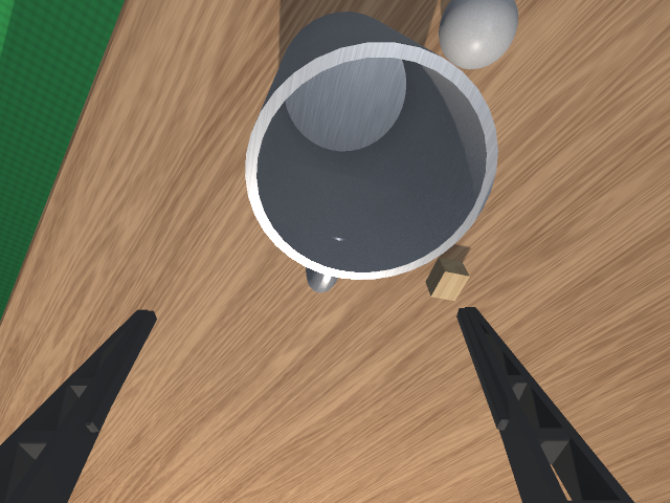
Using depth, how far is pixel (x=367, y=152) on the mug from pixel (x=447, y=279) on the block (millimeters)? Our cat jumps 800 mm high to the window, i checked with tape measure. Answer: 106 mm
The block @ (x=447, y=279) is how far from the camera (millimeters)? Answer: 251 mm
